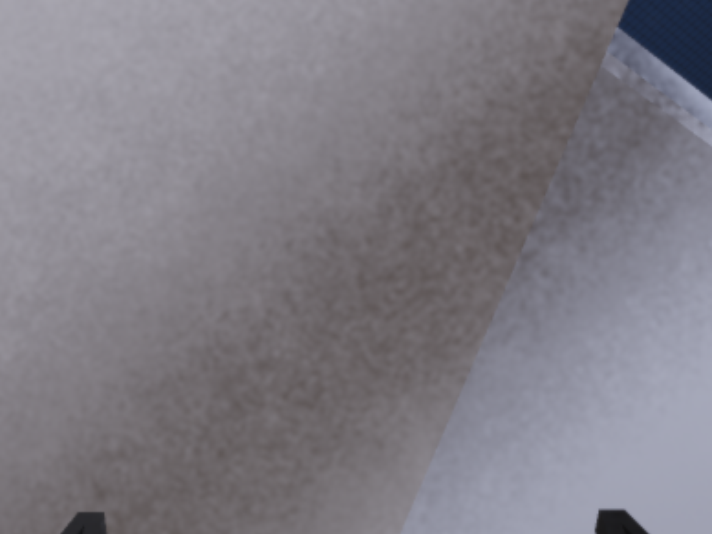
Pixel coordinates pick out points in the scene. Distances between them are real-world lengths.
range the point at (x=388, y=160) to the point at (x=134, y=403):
7.1 centimeters
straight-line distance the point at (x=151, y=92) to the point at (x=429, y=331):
9 centimeters
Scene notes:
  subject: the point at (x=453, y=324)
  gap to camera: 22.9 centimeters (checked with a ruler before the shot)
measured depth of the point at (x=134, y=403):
21.4 centimeters
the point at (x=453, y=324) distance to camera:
22.9 centimeters
